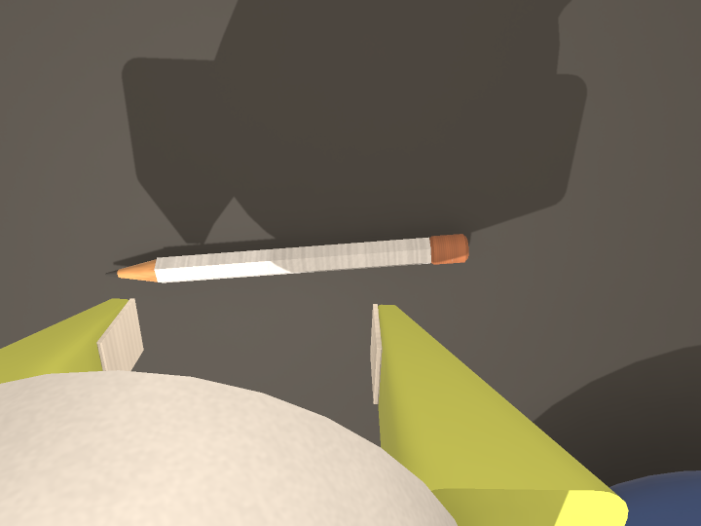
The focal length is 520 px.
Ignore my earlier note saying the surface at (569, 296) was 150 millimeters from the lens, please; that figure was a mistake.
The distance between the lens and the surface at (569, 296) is 173 millimeters.
